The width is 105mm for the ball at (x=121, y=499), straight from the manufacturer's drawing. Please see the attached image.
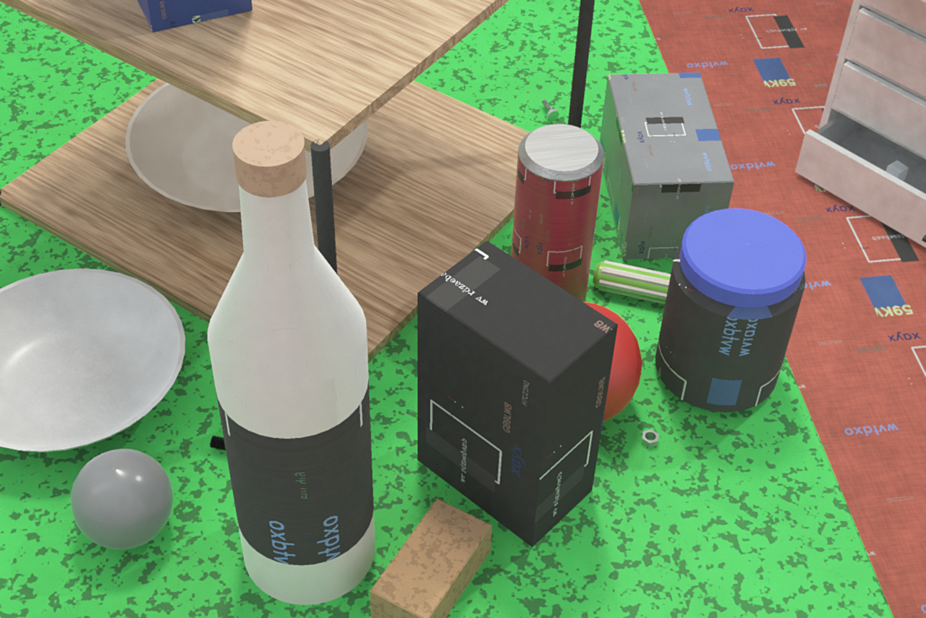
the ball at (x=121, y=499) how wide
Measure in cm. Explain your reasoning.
Actual size = 10.5 cm (given)
Answer: 10.5 cm
